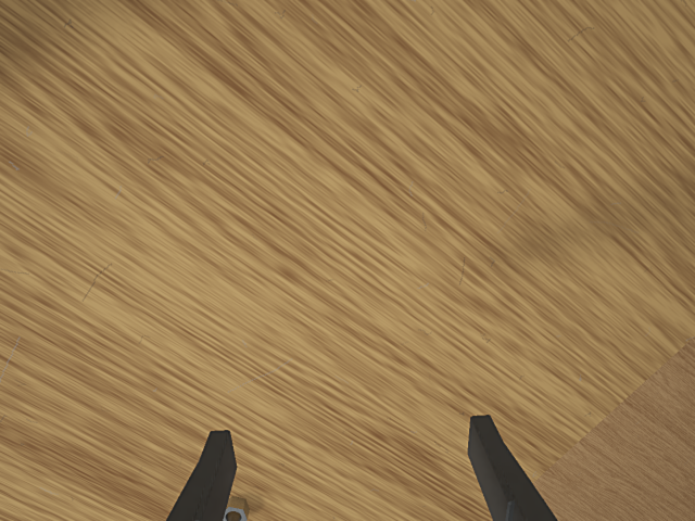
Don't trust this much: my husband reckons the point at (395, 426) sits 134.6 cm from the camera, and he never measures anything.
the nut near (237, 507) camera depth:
26.3 cm
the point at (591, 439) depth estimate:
106.6 cm
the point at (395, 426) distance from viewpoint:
25.8 cm
